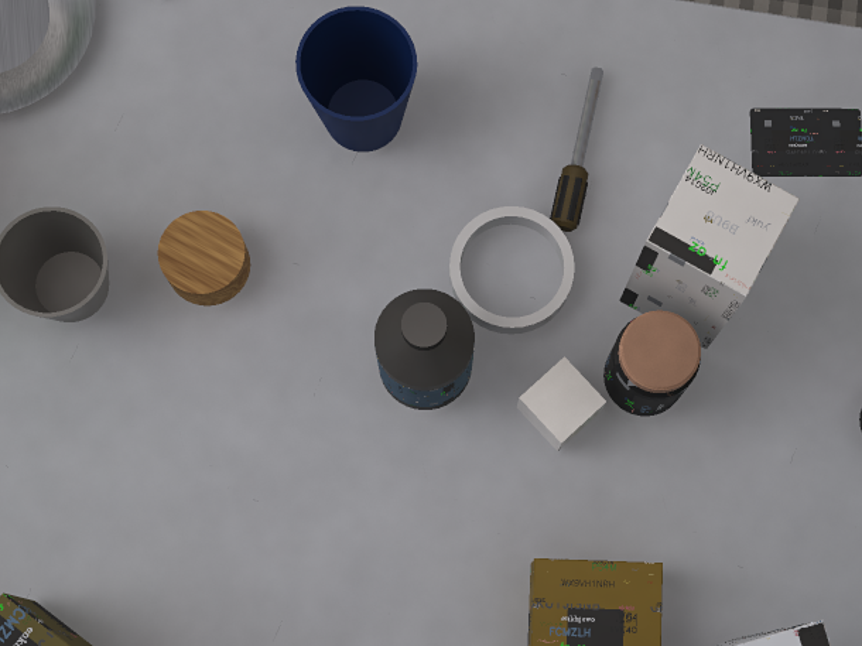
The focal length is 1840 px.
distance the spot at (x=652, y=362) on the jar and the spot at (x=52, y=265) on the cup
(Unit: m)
approximately 0.45m
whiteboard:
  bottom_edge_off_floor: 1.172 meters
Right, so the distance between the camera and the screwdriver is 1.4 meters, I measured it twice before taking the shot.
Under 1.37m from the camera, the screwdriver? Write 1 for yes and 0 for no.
0
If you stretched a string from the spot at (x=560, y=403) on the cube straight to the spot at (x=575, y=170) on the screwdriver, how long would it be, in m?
approximately 0.19m
